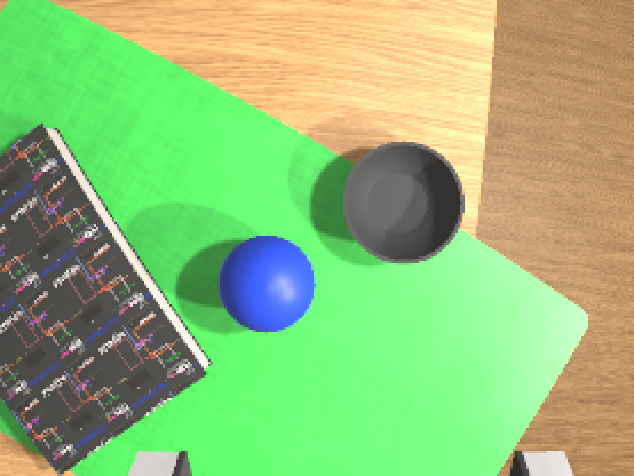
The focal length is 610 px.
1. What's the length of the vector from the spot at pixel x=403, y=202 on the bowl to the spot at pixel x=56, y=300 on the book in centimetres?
~26.4cm
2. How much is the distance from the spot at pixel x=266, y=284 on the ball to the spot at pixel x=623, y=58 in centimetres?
~106cm
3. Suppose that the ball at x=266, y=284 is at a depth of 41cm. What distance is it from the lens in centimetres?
41cm
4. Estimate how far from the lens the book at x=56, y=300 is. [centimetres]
~43.9cm
